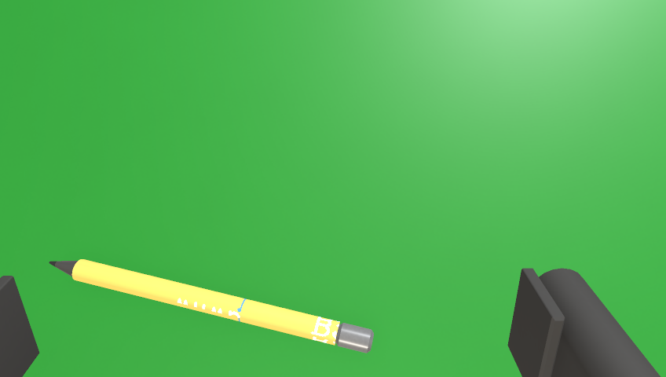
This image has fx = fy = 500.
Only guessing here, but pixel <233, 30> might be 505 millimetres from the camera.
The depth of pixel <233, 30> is 181 millimetres.
